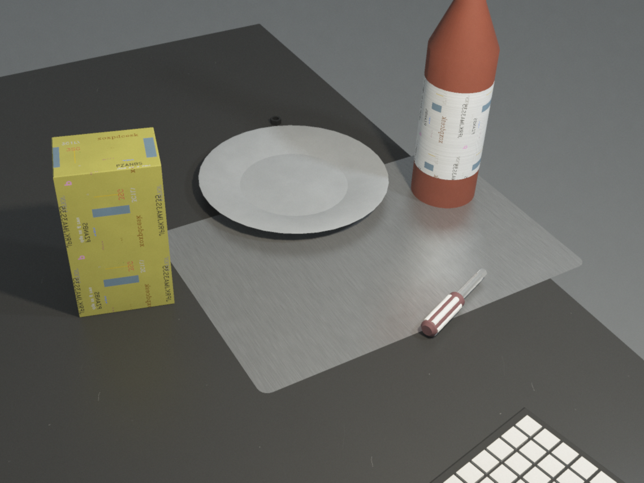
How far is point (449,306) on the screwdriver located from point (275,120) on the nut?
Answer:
~40.3 cm
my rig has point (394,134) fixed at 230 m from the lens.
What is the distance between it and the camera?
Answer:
I think there's been a mix-up: it looks like 233.2 cm, not 230 m.
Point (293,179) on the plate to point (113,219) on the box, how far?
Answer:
~29.7 cm
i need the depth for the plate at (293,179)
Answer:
~104 cm
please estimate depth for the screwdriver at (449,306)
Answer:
~85.5 cm
